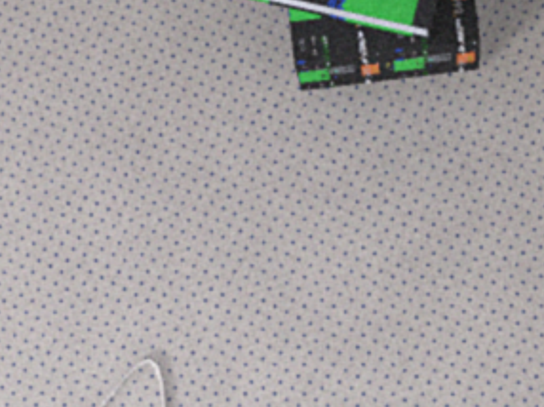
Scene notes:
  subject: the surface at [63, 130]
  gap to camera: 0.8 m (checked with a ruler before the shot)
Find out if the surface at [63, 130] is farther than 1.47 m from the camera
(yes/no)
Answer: no
